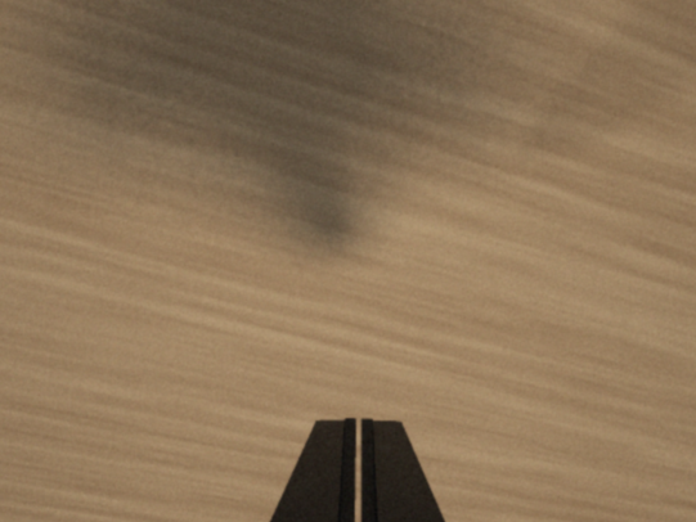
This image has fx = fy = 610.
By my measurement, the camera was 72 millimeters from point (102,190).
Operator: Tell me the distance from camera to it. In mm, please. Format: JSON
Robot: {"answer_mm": 72}
